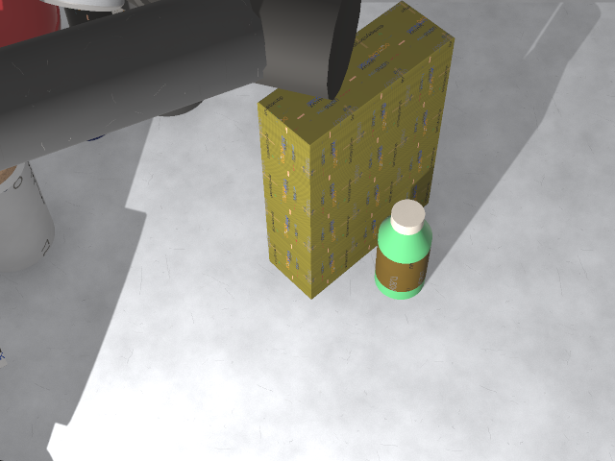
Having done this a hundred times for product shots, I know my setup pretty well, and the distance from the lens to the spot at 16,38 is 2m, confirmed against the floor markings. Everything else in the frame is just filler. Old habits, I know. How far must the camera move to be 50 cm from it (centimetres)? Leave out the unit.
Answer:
150
